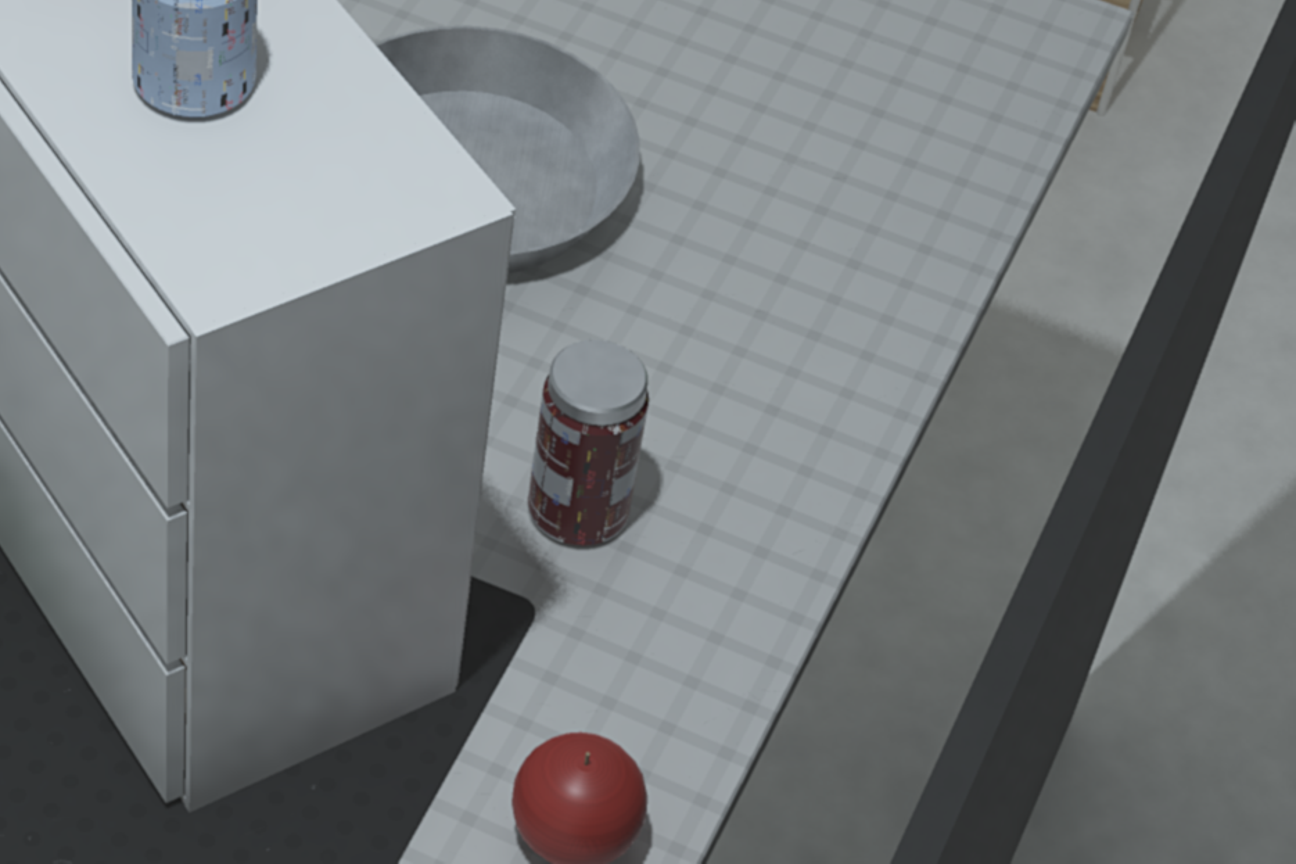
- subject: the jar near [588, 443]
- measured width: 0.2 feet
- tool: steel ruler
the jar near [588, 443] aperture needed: 0.2 feet.
